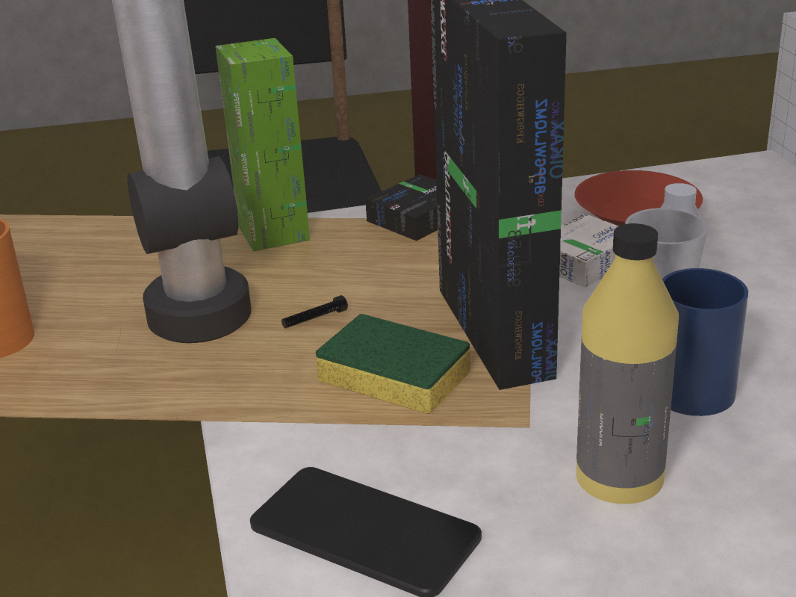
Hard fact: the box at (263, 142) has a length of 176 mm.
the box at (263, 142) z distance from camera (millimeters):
946
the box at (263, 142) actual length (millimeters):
176
